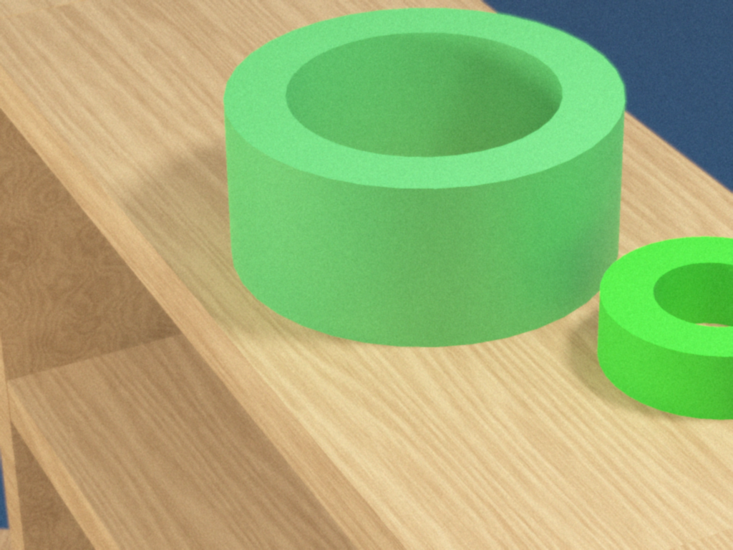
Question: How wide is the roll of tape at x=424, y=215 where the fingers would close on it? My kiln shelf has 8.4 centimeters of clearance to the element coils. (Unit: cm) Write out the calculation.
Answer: Distance ≈ 65.6 cm
Endpoints: (227, 177), (621, 177)
Size in the image = 621 − 227 = 394 px
Focal length ≈ 2410 px
Actual size = distance × size in the image / focal length = 65.6 × 394 / 2410 = 10.7 cm
